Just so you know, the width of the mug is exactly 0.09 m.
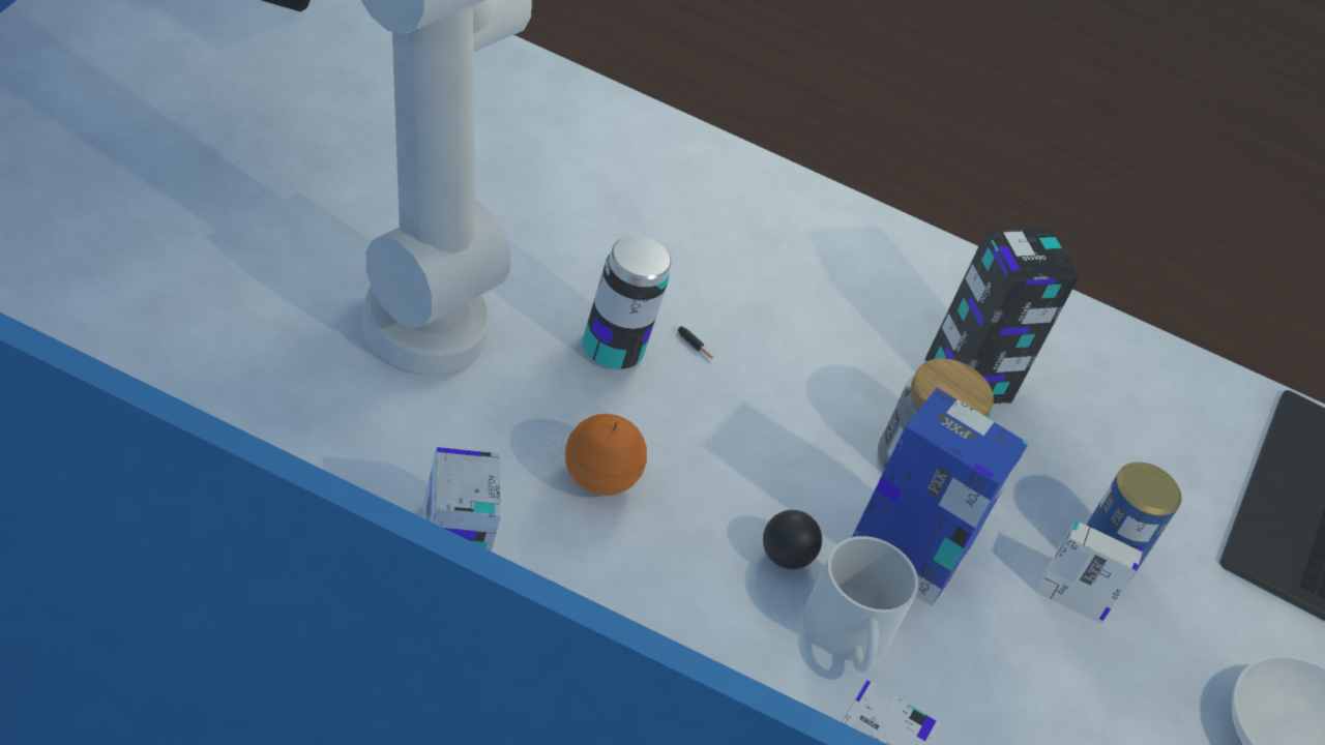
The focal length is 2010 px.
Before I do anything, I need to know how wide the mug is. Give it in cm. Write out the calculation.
Physical size ≈ 9.0 cm, as given
No estimate is needed, so the answer is 9.0 cm.
